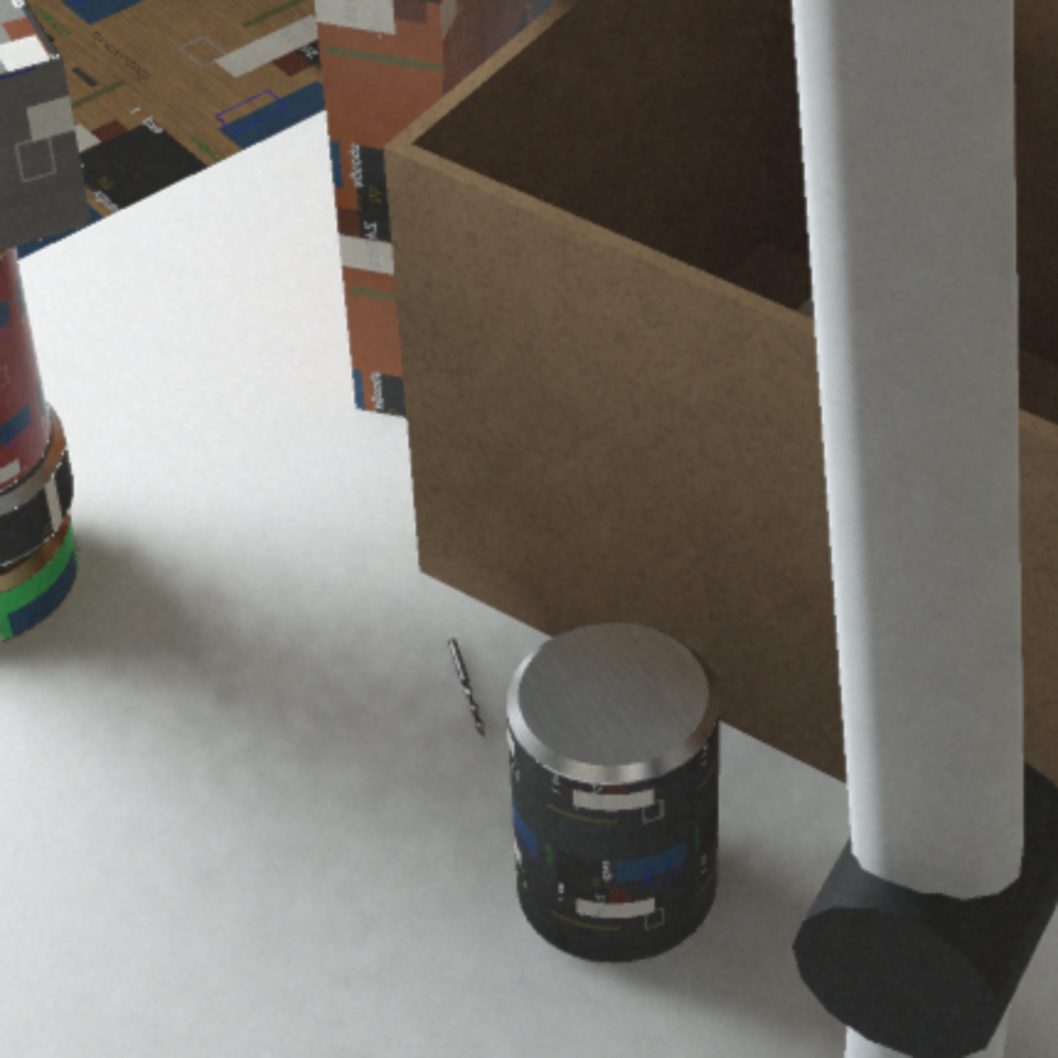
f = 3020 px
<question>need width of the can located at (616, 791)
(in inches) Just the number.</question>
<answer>2.8</answer>
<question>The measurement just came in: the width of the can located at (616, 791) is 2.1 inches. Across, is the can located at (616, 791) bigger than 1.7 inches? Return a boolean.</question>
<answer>True</answer>
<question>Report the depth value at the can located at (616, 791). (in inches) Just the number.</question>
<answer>30.2</answer>
